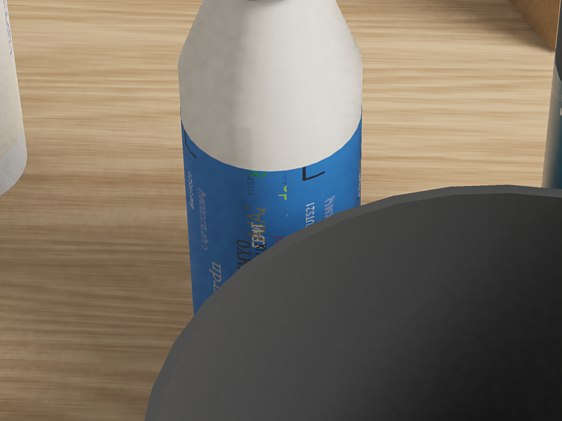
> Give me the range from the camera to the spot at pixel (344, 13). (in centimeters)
73.4 cm
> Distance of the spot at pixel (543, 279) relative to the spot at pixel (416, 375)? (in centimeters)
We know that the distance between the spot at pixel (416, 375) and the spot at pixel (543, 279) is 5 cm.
5 cm
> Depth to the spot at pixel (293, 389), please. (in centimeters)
57.9 cm
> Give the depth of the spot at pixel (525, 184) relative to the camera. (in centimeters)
69.4 cm
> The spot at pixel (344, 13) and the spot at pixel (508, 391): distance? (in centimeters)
19.6 cm
